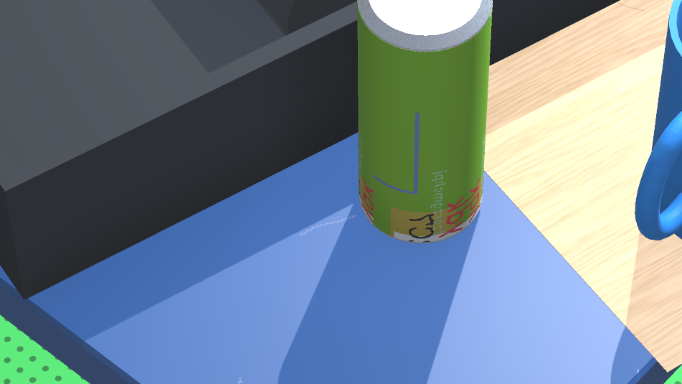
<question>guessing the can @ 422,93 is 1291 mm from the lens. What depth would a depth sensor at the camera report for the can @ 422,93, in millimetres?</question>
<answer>It's 1070 mm away.</answer>
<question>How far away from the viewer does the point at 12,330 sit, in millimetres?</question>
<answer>I'd estimate 2066 mm.</answer>
